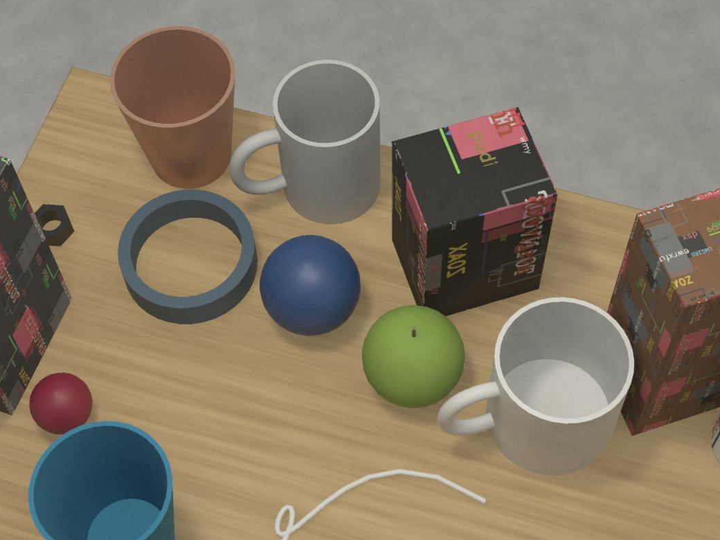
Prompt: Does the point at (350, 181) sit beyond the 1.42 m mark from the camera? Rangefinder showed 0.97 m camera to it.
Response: no

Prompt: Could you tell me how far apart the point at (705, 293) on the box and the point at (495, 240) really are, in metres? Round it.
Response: 0.17

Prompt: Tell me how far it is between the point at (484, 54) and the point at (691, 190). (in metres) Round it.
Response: 0.37

